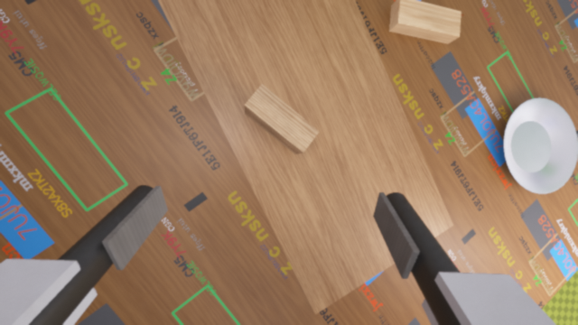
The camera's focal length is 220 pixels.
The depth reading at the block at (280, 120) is 25 centimeters.
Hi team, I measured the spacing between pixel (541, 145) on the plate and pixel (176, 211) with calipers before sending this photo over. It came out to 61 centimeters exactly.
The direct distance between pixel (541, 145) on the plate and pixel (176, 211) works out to 61 centimeters.
